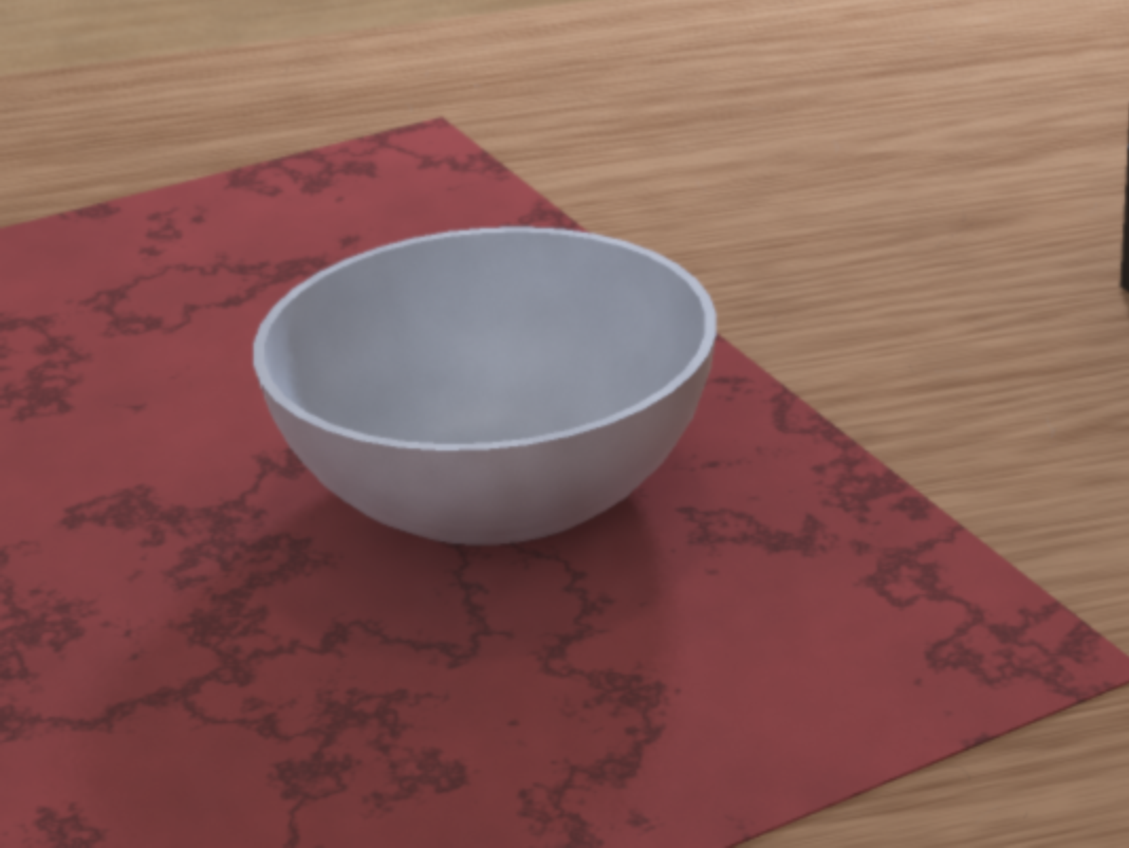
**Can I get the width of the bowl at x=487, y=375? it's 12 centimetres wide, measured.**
12 centimetres

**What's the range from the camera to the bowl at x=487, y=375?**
74.2 centimetres

